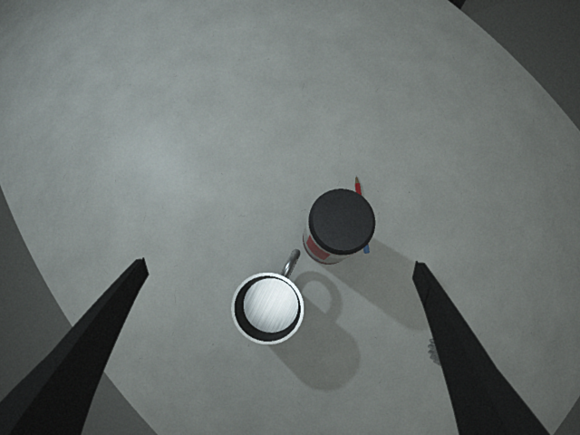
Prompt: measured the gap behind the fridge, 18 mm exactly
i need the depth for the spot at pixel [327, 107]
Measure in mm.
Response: 482

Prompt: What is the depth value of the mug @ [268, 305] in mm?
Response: 417

